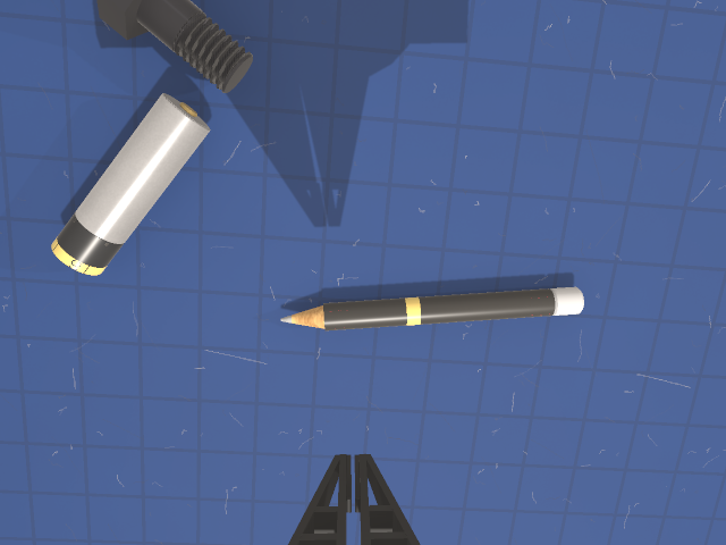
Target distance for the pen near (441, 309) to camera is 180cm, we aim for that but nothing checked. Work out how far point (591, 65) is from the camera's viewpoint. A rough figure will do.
19cm.
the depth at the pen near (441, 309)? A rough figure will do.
20cm.
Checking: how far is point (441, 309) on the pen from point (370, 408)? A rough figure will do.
5cm.
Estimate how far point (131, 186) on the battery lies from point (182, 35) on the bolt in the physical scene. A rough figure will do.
5cm.
